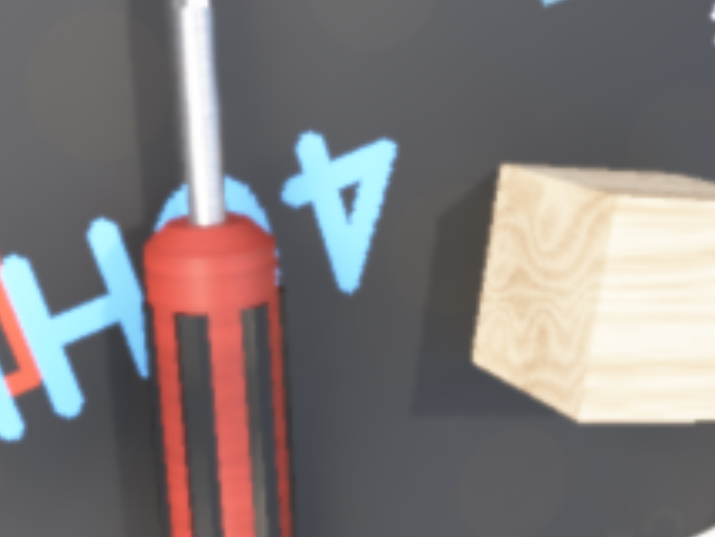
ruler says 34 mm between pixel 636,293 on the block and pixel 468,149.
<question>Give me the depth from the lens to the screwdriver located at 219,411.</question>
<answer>175 mm</answer>
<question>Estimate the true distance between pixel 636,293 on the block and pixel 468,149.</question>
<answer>34 mm</answer>
